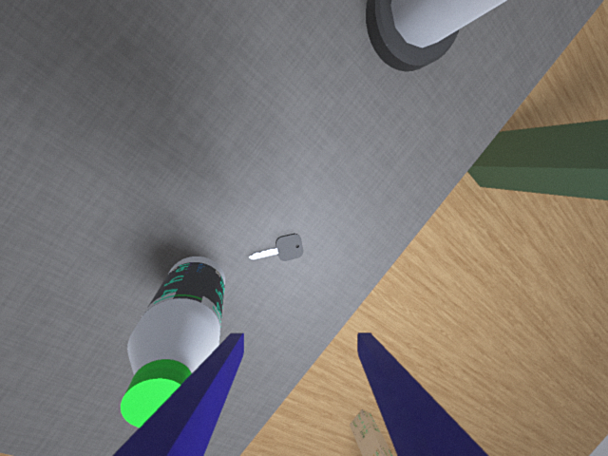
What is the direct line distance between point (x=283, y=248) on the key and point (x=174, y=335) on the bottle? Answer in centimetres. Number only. 13.4
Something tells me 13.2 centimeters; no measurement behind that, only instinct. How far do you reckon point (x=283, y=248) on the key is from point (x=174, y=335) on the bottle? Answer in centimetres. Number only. 13.4
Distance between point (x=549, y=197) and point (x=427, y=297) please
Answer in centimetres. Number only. 102.1
